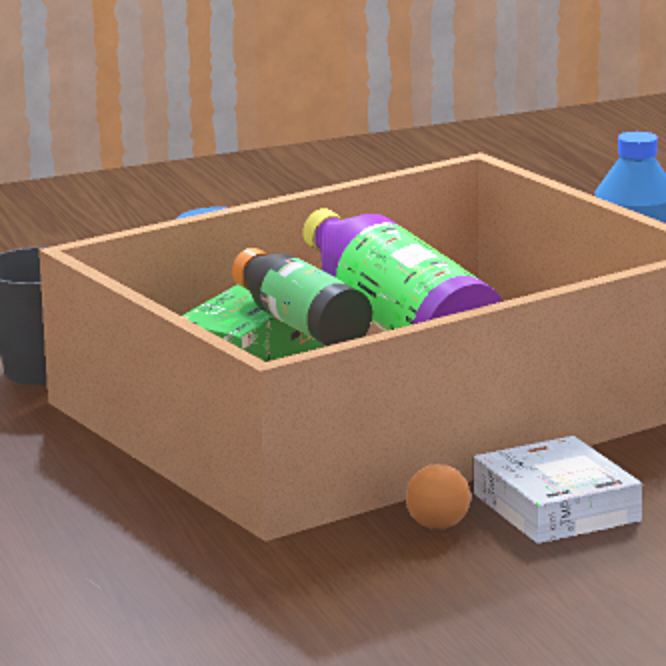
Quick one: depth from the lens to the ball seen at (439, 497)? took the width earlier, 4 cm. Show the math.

Physical size ≈ 4.0 cm (as stated)
Edge pixels: (407, 497), (469, 497)
Apparent size = 469 - 407 = 62 px
Focal length ≈ 2680 px
Depth = focal length × physical size / apparent size = 2680 × 4.0 / 62 = 172.9 cm
